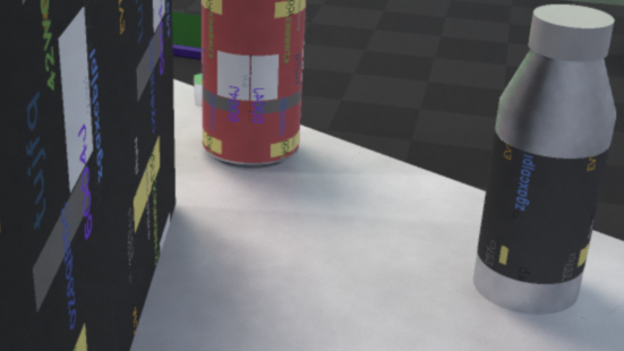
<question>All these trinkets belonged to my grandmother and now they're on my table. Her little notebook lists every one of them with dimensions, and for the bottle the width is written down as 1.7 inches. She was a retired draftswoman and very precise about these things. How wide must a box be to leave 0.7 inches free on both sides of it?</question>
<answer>3.1 inches.</answer>
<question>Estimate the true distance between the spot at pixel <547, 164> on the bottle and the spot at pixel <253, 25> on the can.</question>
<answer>6.8 inches.</answer>
